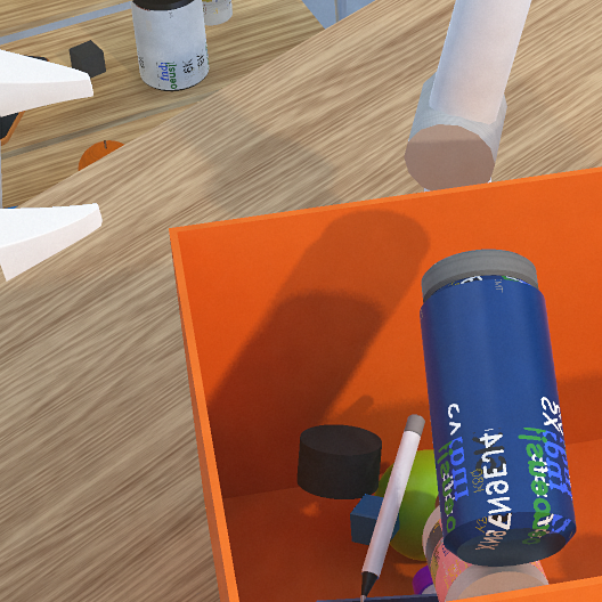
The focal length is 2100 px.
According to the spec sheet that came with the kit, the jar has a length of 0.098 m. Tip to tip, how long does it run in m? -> It's 0.098 m long.
